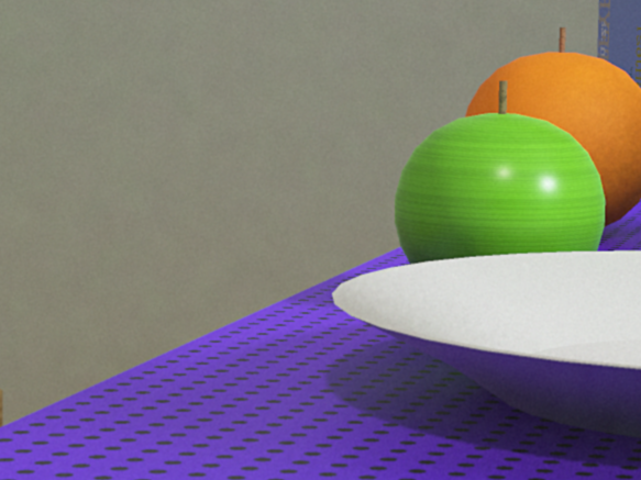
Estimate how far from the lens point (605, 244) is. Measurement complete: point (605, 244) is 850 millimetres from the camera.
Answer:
850 millimetres.
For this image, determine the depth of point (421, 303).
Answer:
553 millimetres.
